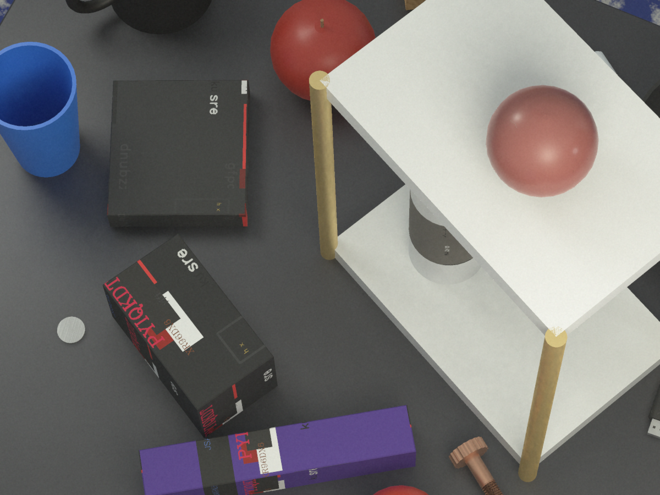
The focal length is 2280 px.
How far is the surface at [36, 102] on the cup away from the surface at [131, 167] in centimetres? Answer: 9 centimeters
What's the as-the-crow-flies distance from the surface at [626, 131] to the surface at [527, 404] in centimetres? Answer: 30 centimeters
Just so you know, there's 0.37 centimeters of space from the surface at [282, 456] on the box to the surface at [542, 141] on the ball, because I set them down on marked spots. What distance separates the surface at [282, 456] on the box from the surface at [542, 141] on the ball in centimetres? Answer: 0.37 centimeters can't be right. It looks like about 38 centimeters.
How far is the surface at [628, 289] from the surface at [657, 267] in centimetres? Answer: 4 centimeters
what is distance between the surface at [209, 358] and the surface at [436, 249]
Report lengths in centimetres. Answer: 18 centimeters
